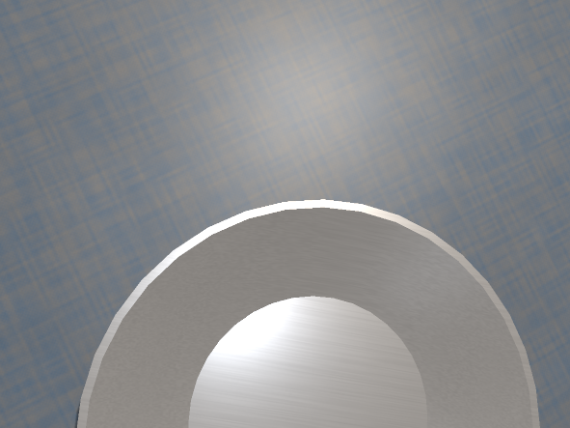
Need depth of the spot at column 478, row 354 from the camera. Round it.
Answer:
around 22 cm
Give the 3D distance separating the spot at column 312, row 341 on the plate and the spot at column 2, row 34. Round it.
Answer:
around 18 cm
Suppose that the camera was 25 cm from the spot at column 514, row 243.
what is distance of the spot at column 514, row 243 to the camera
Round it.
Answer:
25 cm
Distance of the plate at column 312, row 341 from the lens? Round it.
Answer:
around 23 cm
